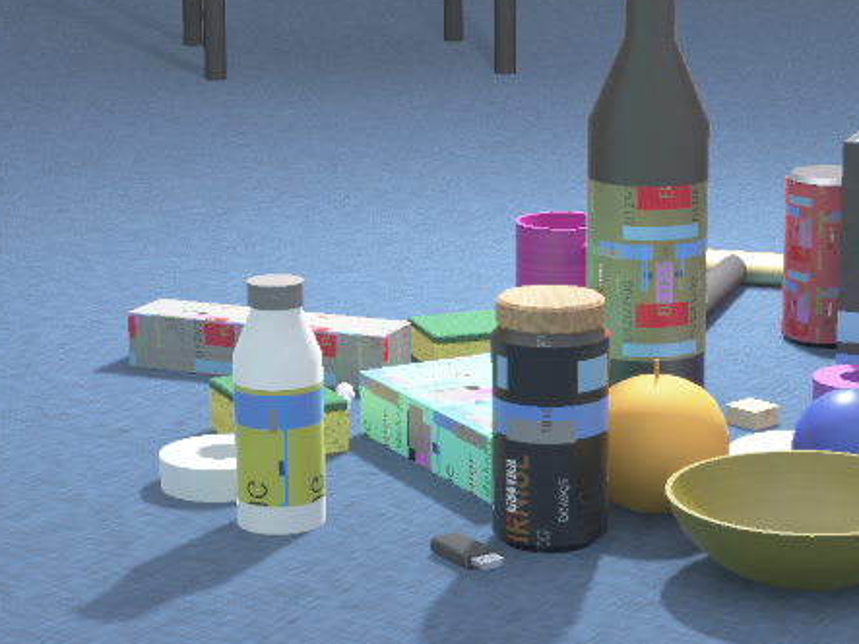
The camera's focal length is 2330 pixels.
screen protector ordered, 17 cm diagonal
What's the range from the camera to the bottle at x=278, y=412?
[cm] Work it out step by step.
Real size: about 13.8 cm
Opposite edges: (275, 274), (281, 532)
Size in the image = sqrt((281 - 275)^2 + (532 - 274)^2) = 258 px
Depth = focal length * real size / size in the image = 2330 * 13.8 / 258 = 124.6 cm
